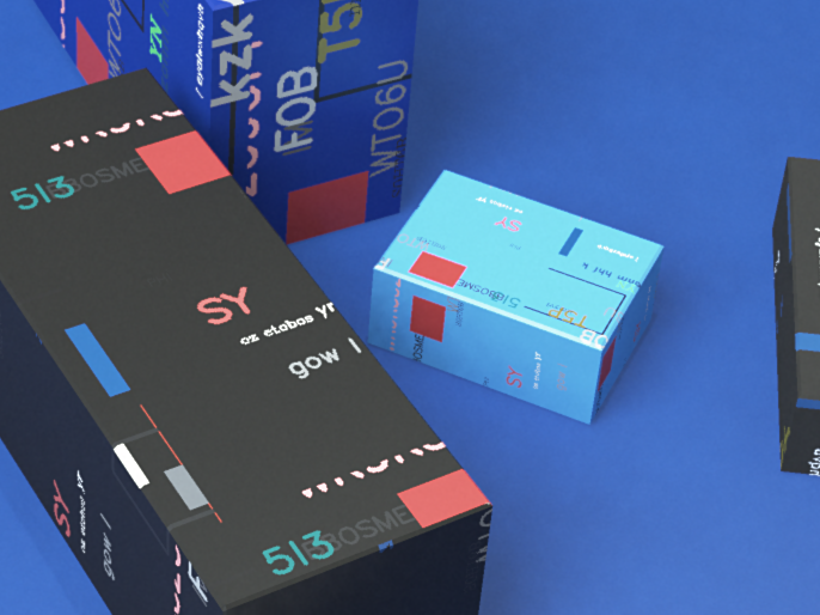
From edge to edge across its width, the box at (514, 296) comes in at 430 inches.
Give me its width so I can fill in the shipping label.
About 2.8 inches, going by the photo. Is 430 inches a typo?

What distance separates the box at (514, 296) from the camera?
It's 27.3 inches away.

